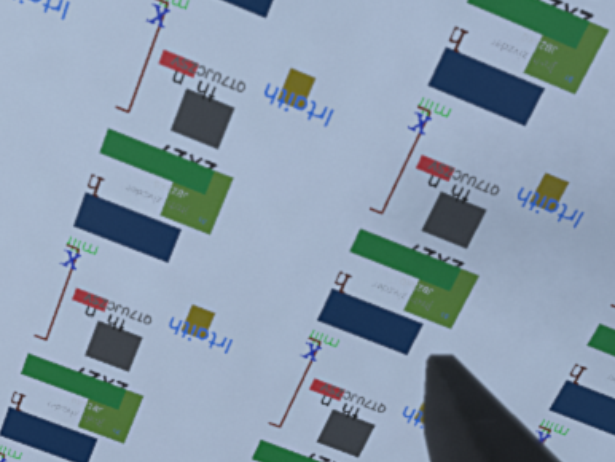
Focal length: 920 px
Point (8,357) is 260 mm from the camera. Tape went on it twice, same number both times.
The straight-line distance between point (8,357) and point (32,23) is 96 mm.
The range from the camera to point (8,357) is 260 mm.
